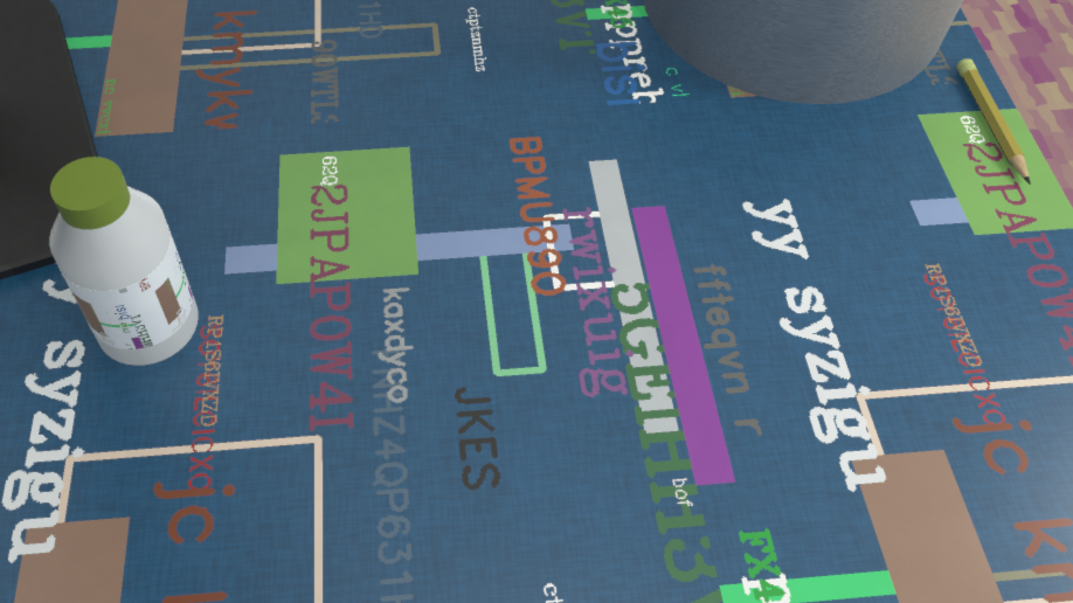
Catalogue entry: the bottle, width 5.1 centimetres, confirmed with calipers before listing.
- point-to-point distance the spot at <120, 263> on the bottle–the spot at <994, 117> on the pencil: 51.5 centimetres
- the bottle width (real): 5.1 centimetres
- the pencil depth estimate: 64.9 centimetres
